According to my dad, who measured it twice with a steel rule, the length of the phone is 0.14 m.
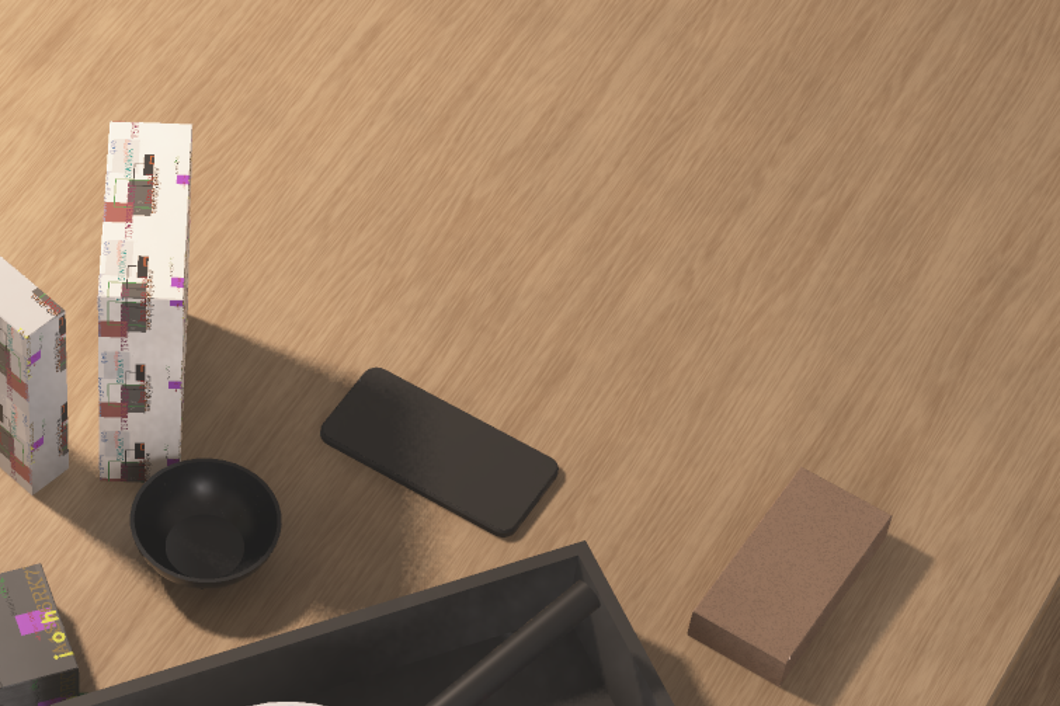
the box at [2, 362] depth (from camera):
1.96 m
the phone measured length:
0.14 m
